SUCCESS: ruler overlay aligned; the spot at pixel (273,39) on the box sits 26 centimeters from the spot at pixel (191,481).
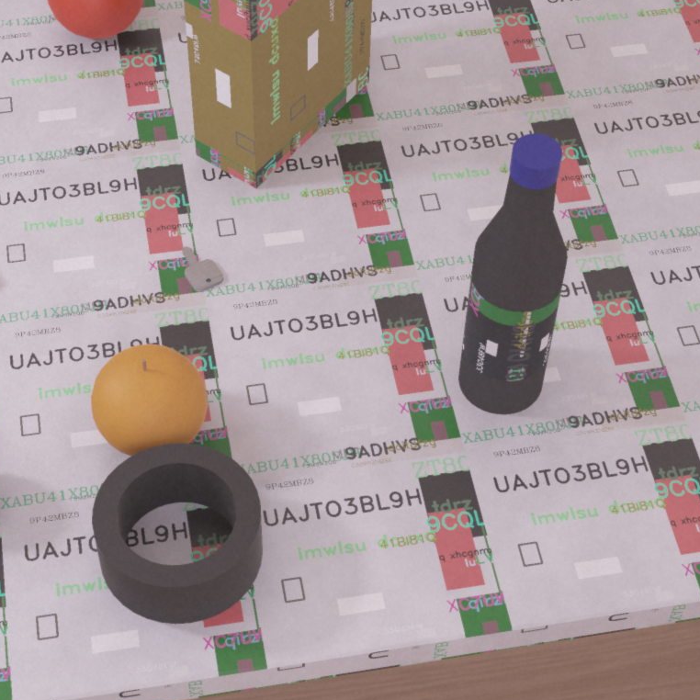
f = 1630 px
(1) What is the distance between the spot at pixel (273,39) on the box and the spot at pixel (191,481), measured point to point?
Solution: It comes to 26 centimeters.
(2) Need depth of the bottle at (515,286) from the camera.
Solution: Depth: 81.6 centimeters.
